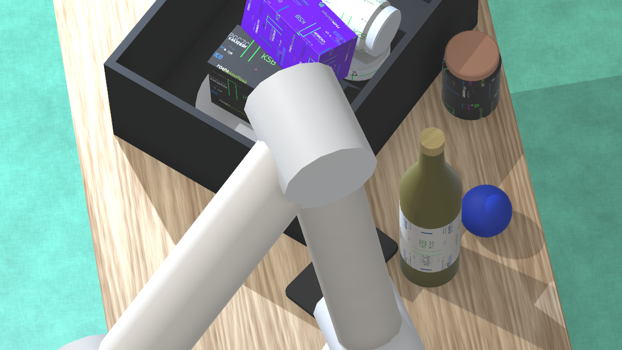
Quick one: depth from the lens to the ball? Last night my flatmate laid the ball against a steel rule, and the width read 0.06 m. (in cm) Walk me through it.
Physical span = 6.0 cm (your figure)
Edges: (462, 210), (511, 211)
Apparent span = √((511 - 462)² + (211 - 210)²) = 49 px
Focal length ≈ 3260 px
Depth = focal length · physical span / apparent span = 3260 · 6.0 / 49 = 399.2 cm
